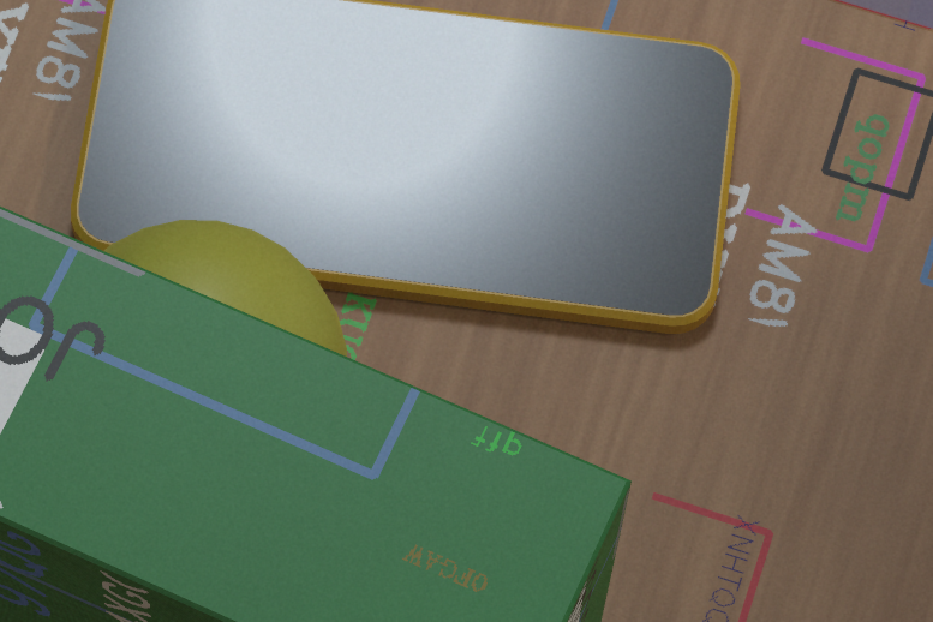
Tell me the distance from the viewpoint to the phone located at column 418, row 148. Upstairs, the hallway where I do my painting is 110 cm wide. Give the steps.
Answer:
True size ~ 15.2 cm
Opposite edges: (88, 110), (727, 193)
Size in the image = sqrt((727 - 88)**2 + (193 - 110)**2) = 644 px
Focal length ~ 4220 px
Depth = focal length * true size / size in the image = 4220 * 15.2 / 644 = 99.6 cm
